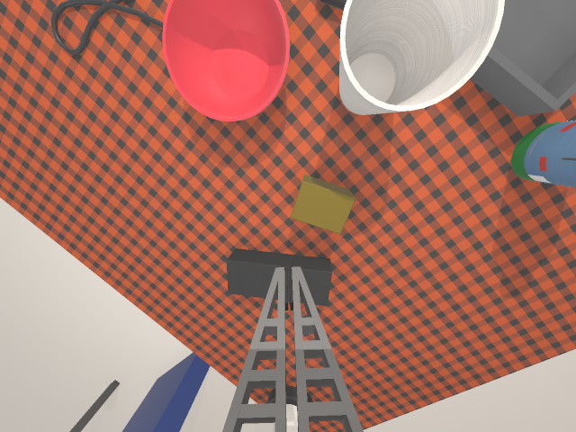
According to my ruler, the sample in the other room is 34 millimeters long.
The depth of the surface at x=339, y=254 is 290 millimeters.
